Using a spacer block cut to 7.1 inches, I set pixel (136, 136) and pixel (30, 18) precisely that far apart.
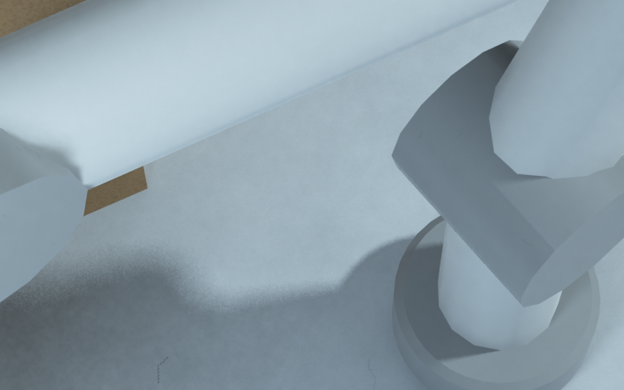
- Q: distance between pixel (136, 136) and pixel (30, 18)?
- 7.1 inches
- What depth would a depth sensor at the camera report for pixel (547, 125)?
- 28.7 inches
